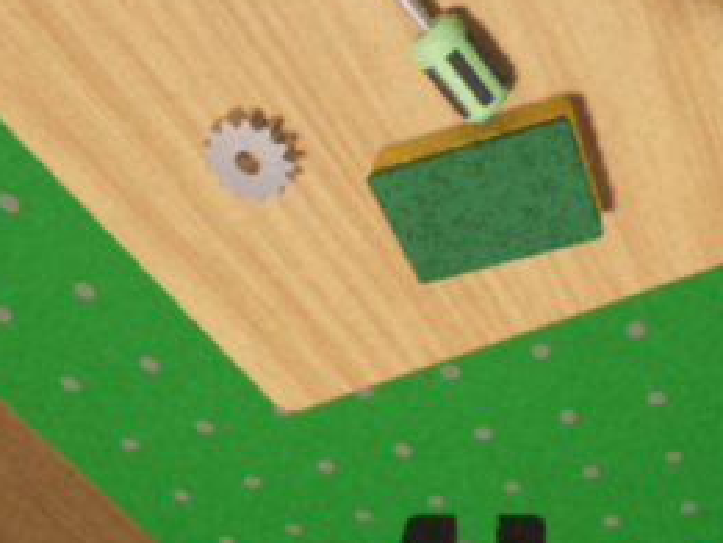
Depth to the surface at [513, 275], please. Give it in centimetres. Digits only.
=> 39.4
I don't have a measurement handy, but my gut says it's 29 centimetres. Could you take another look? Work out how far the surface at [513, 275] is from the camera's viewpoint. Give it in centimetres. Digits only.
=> 39.4
